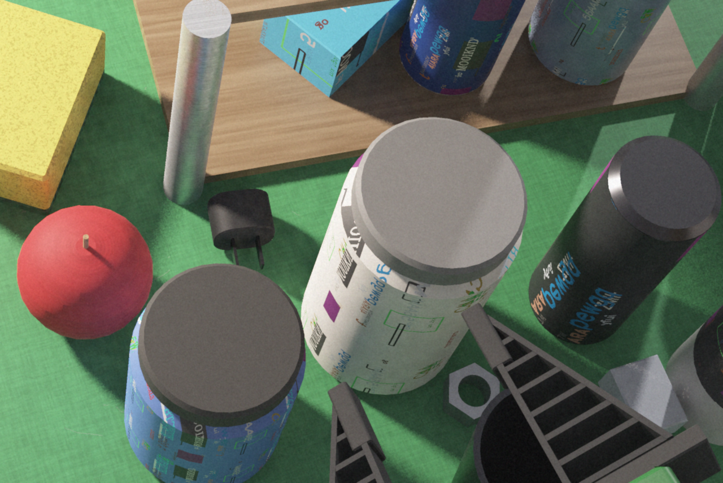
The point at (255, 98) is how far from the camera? Estimated at 759 mm.
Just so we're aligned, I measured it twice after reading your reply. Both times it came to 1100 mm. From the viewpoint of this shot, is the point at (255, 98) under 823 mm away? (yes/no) no
